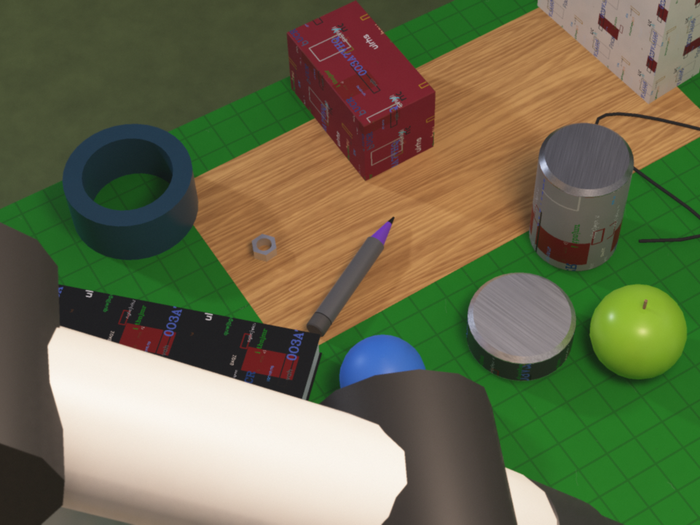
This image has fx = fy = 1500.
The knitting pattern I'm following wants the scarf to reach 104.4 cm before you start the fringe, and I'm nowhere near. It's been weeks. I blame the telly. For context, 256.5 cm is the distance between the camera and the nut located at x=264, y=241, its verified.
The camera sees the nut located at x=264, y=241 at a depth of 256.5 cm.
